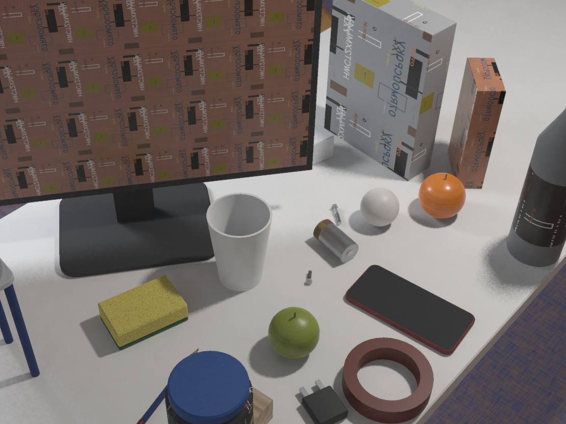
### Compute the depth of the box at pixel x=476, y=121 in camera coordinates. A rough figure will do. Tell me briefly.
It's about 116 cm away.

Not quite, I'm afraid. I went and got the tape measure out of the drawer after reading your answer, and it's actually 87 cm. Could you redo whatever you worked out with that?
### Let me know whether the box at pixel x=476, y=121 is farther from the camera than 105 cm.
no

